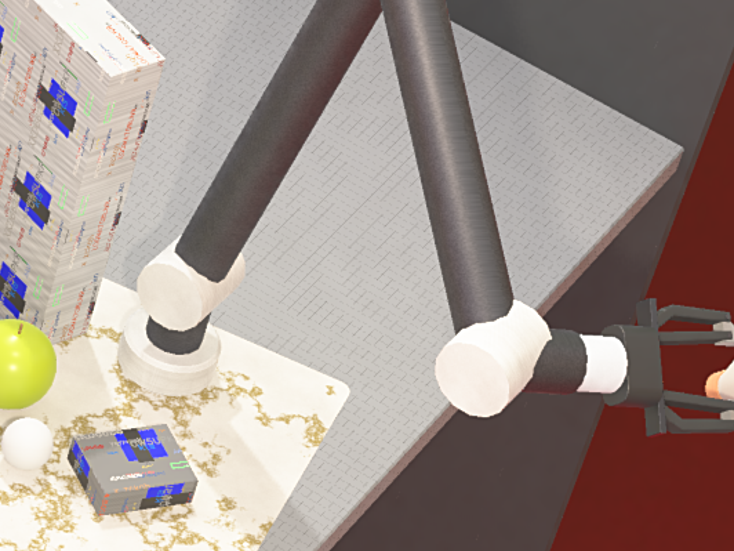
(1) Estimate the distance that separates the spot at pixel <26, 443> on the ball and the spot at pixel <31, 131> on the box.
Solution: 0.9ft
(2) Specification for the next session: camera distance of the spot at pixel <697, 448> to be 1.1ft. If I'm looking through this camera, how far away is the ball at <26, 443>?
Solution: 14.1ft
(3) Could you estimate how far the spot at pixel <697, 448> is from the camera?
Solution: 18.7ft
